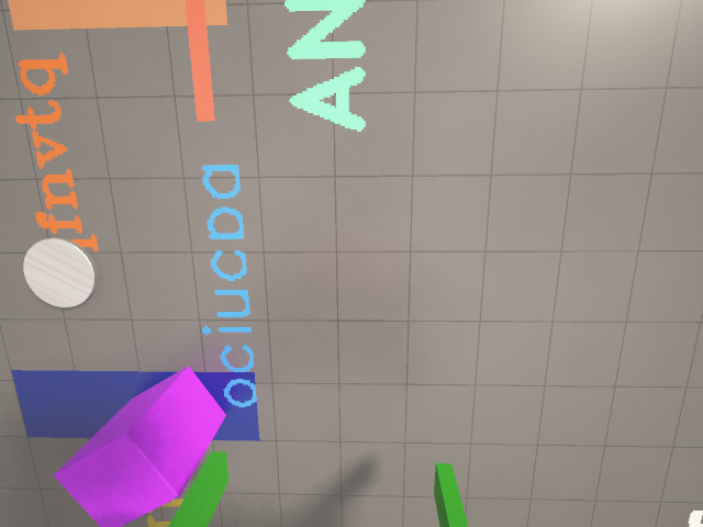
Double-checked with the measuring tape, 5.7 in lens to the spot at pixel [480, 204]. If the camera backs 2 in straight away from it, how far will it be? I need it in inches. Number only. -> 7.7
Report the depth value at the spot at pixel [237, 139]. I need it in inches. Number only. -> 5.6
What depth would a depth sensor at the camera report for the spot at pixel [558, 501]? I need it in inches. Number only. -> 6.9
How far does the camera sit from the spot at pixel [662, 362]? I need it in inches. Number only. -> 6.2
